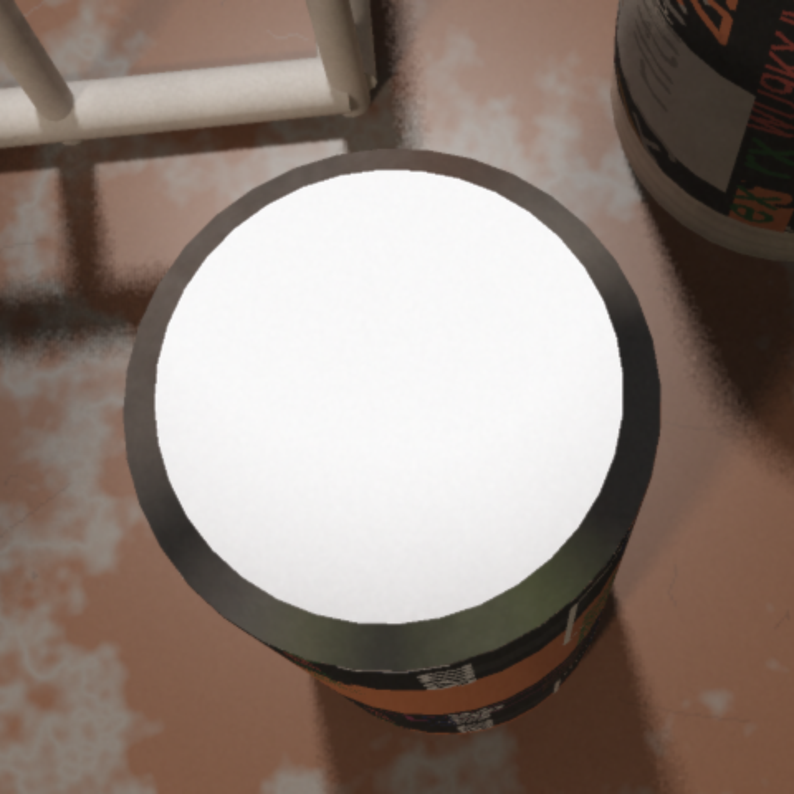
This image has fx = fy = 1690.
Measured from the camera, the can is 6.4in away.
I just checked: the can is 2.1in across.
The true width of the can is 2.1in.
